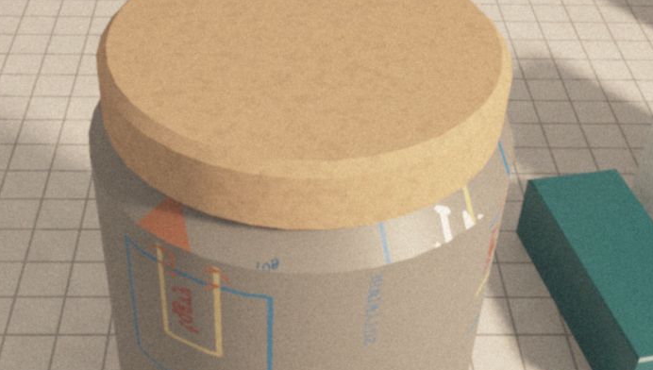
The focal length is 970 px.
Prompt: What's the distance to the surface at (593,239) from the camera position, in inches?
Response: approx. 11.2 in

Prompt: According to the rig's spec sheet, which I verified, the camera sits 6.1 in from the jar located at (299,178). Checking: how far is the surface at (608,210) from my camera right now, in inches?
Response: approx. 11.6 in

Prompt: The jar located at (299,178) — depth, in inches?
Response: 6.1 in

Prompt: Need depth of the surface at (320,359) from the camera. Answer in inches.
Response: approx. 7 in

